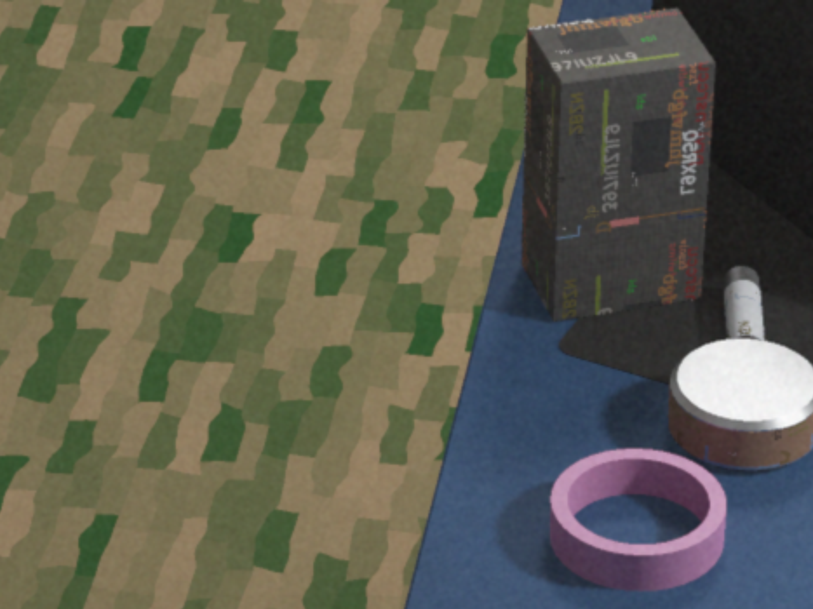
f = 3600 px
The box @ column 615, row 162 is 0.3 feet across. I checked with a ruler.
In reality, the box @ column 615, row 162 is 0.3 feet wide.
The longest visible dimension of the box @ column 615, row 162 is 0.5 feet.
